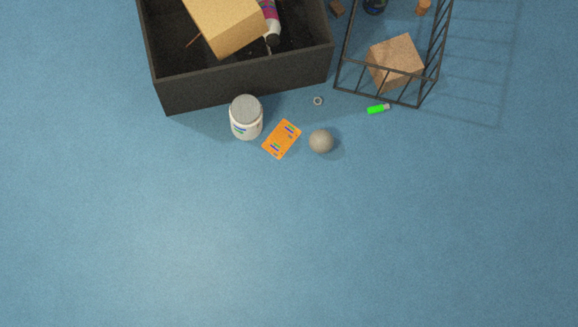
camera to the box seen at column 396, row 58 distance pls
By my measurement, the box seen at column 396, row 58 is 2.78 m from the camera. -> 2.78 m.
